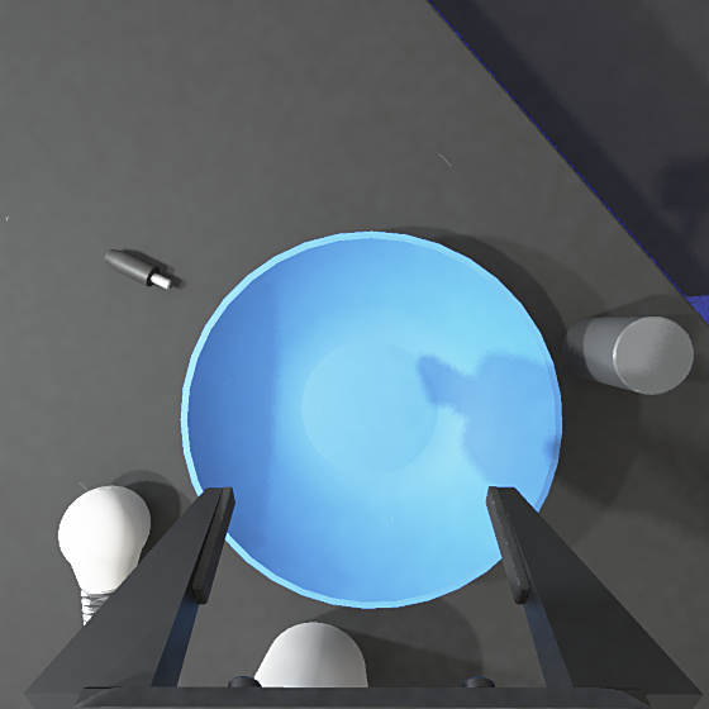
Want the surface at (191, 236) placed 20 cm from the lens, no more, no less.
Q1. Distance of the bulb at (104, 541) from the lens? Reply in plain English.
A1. It's about 23.4 cm away.

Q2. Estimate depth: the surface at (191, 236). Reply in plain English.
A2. Depth: 26.3 cm.

